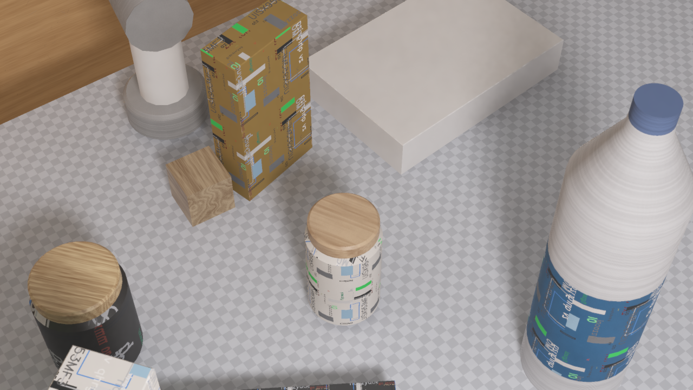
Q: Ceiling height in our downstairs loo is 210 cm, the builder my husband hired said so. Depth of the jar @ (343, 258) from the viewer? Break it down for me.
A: Real size ≈ 6.1 cm
Edge pixels: (306, 259), (381, 259)
Size in pixels = 381 − 306 = 75 px
Focal length ≈ 1030 px
Depth = focal length × real size / size in pixels = 1030 × 6.1 / 75 = 83.8 cm
